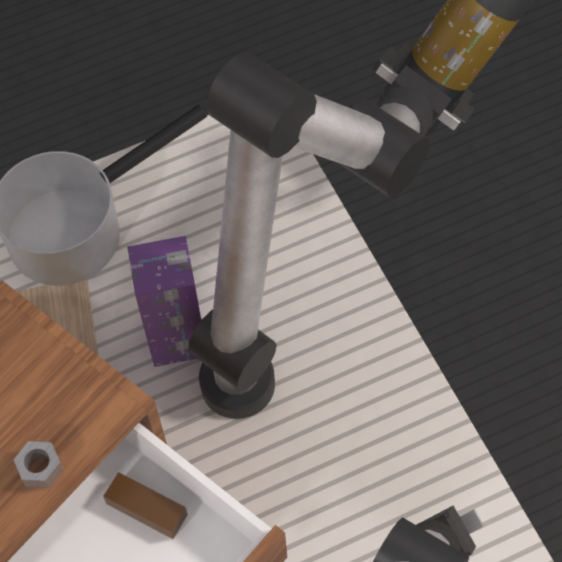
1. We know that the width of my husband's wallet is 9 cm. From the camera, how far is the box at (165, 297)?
170 cm
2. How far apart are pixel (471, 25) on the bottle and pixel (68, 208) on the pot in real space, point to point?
66 cm
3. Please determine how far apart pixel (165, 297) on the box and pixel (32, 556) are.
46 cm
